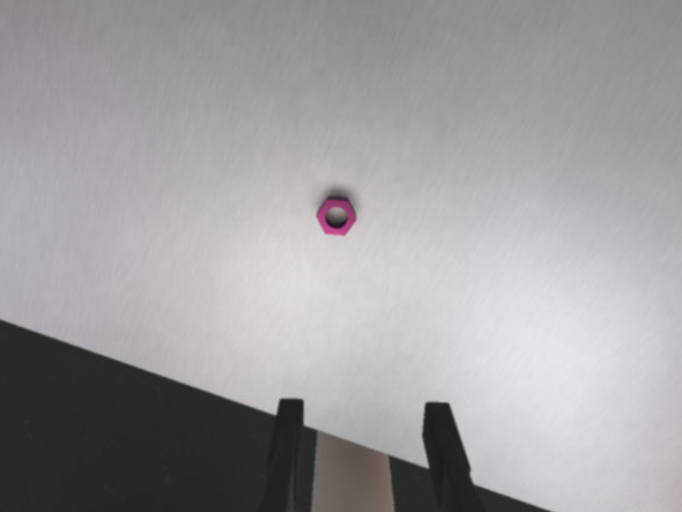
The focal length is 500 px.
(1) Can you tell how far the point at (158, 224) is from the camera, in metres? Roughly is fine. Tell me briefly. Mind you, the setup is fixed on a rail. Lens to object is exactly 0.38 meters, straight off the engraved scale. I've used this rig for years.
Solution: From what you told me, 0.38 meters.
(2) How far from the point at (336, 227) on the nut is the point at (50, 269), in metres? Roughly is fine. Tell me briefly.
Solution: Straight line: 0.23 meters.
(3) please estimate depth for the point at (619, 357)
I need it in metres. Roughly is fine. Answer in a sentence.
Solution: The camera is 0.42 meters from the point at (619, 357).
